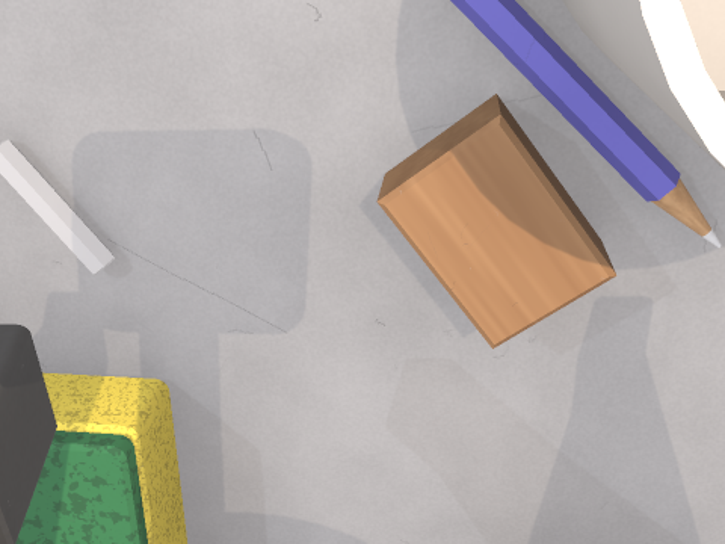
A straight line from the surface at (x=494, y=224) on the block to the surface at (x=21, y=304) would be 10.8 cm long.
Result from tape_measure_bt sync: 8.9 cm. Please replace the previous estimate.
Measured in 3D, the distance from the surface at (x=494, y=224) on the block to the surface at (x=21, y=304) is 8.9 cm.
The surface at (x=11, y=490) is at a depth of 7.9 cm.
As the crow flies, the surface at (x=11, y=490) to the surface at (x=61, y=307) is 7.5 cm.
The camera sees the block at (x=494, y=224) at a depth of 11.7 cm.
